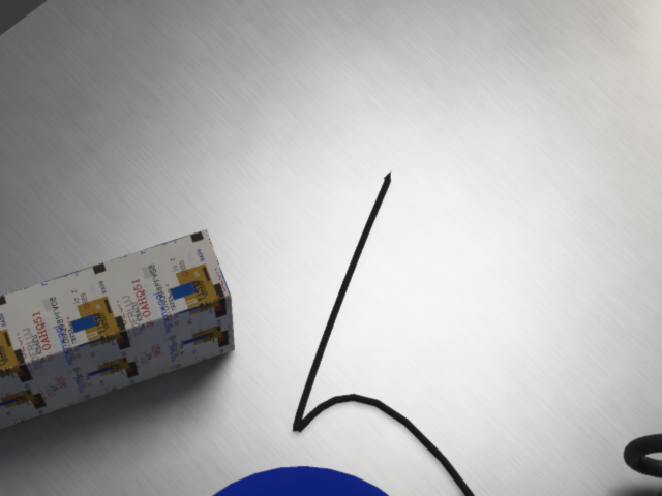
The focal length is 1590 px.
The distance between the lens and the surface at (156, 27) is 39 in.
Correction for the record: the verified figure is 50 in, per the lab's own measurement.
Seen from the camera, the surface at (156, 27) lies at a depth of 50 in.
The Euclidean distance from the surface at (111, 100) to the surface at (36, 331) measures 10.3 in.
